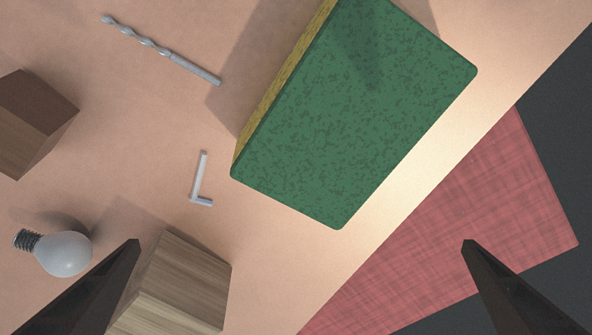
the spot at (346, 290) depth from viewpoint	0.274 m.
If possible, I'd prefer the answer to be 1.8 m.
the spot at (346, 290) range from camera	0.274 m.
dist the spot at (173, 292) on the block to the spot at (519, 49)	0.219 m.
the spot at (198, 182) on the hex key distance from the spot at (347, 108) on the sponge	0.101 m.
